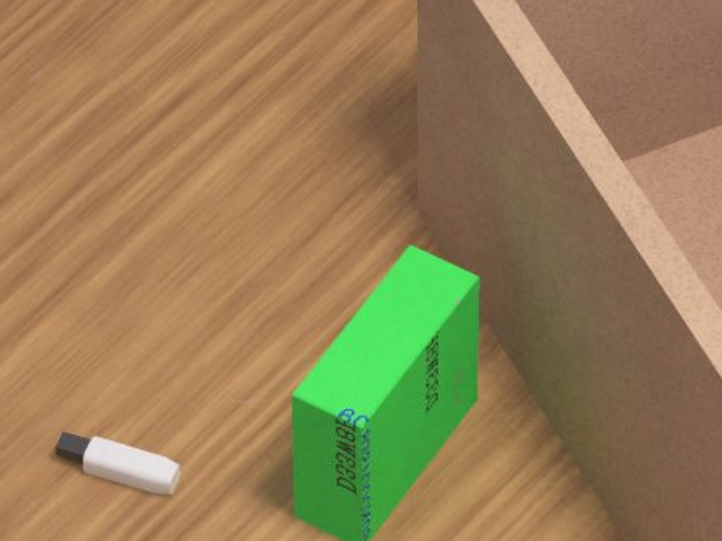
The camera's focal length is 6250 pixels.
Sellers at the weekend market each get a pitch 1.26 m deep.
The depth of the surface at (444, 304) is 2.31 m.
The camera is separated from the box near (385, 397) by 2.28 m.
